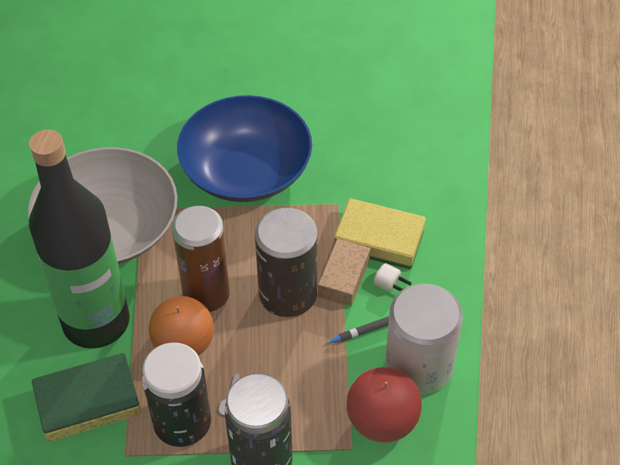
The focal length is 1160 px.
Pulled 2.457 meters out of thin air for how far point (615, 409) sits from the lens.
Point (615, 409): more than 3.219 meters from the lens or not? Nope
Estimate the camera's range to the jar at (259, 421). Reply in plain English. Relative to the camera, the jar at (259, 421) sits at a depth of 1.077 meters.
